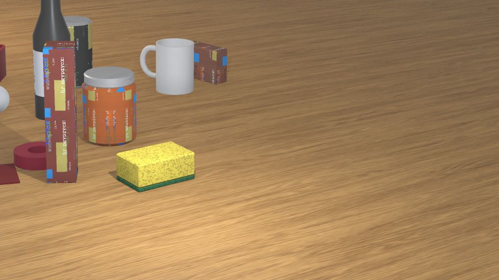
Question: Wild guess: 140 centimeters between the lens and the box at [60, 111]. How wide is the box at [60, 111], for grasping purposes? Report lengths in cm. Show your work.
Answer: Depth ≈ 142.0 cm
Endpoints: (44, 112), (76, 111)
Apparent size = sqrt((76 - 44)^2 + (112 - 111)^2) = 32 px
Focal length ≈ 1040 px
Real size = depth * apparent size / focal length = 142.0 * 32 / 1040 = 4.4 cm
